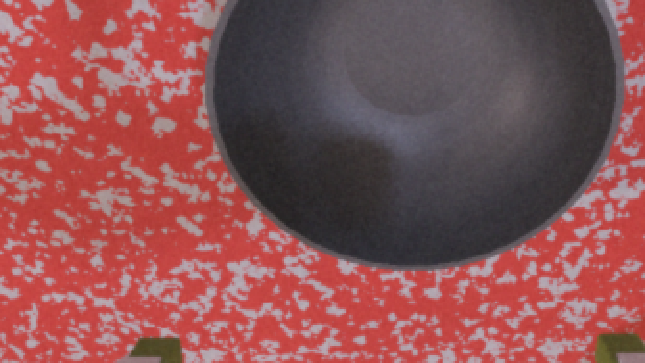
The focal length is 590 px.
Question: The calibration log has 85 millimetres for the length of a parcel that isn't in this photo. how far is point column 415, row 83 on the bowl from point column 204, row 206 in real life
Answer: They're about 134 millimetres apart.

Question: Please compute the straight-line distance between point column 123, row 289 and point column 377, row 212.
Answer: I get 175 millimetres.

